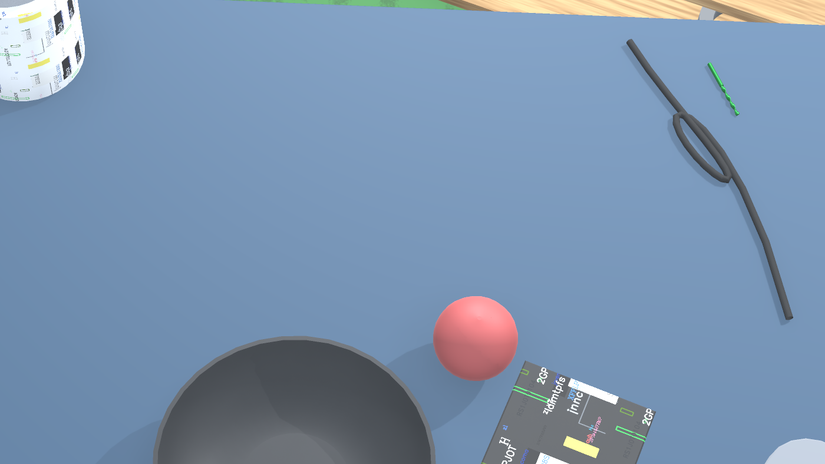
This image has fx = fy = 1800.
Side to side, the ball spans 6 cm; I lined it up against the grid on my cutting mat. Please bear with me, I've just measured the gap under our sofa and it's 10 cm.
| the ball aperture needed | 6 cm |
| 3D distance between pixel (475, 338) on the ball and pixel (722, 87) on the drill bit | 35 cm |
